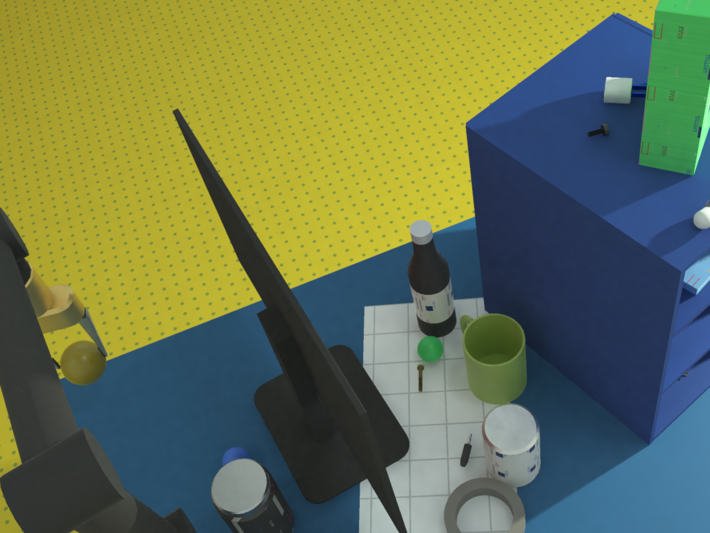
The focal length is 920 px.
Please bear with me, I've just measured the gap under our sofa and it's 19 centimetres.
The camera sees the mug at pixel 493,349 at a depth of 137 centimetres.
